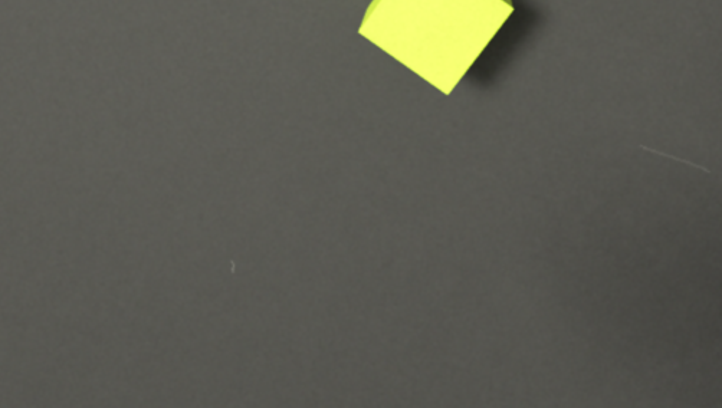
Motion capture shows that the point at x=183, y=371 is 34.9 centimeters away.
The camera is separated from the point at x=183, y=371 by 34.9 centimeters.
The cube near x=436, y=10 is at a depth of 26.1 centimeters.
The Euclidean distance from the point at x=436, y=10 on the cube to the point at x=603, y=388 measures 15.3 centimeters.
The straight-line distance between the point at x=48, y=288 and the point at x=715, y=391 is 22.9 centimeters.
